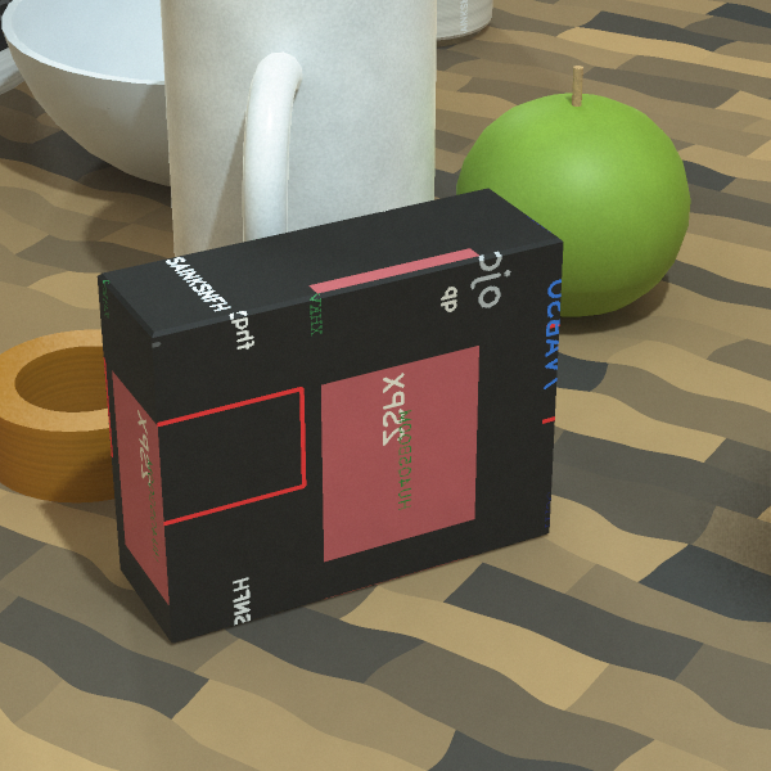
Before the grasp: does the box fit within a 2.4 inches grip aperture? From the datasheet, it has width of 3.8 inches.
No.

